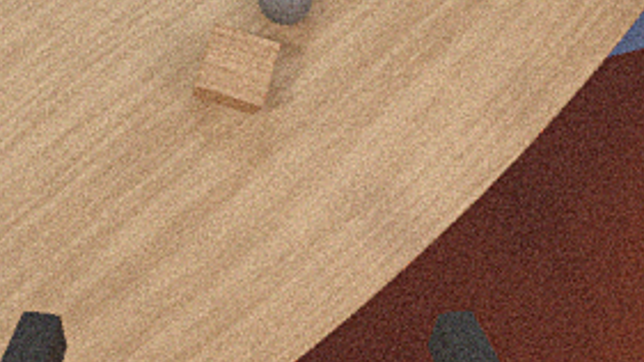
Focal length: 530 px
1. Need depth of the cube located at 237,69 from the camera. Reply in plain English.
The camera sees the cube located at 237,69 at a depth of 35.3 centimetres.
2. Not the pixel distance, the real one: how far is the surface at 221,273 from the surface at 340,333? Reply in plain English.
In the real scene, the surface at 221,273 and the surface at 340,333 are separated by 64.1 centimetres, point to point.
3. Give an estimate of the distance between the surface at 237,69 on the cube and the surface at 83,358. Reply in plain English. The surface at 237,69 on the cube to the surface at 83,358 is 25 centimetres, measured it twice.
The vector from the surface at 237,69 on the cube to the surface at 83,358 has a length of 25 centimetres.
